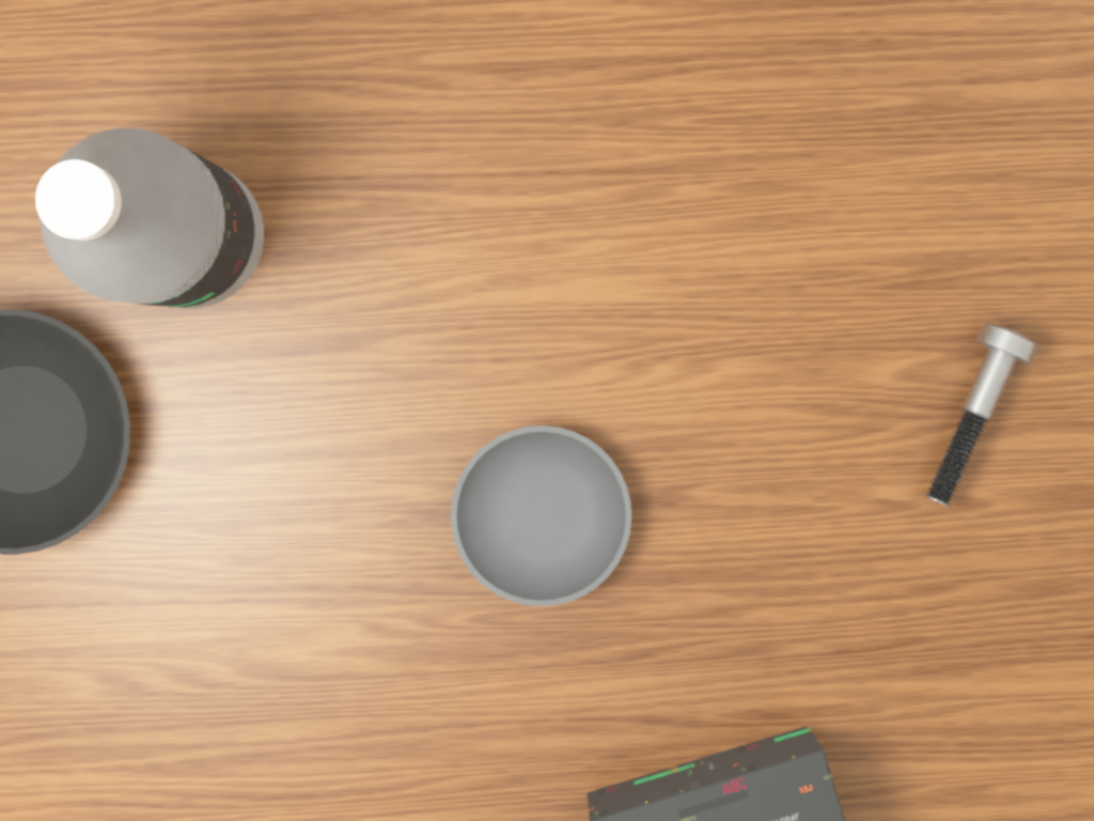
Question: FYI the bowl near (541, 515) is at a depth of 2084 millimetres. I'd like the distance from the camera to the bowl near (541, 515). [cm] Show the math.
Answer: Distance ~ 208.4 cm (given)
There's nothing to calculate: the depth is 208.4 cm.
